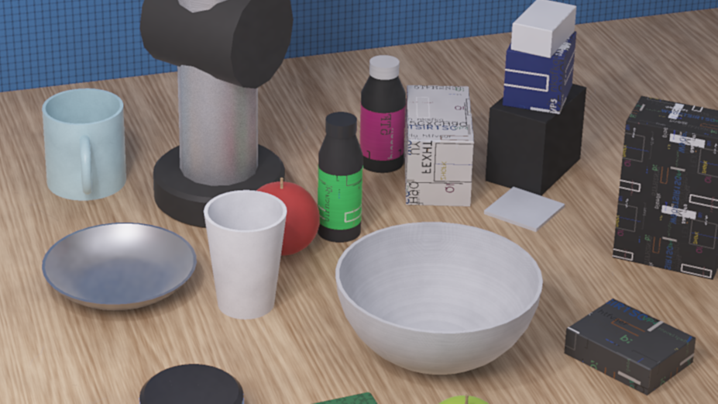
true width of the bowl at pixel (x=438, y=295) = 0.17 m
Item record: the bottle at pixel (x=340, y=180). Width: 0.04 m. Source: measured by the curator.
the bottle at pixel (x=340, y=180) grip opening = 0.04 m
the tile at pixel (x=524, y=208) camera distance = 1.72 m
